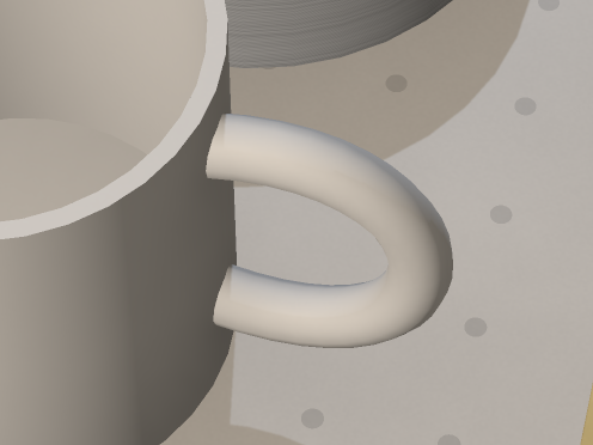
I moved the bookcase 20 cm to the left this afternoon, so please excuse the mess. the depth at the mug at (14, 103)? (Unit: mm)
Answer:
581 mm.
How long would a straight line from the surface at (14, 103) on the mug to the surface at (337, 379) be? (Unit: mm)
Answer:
74 mm.
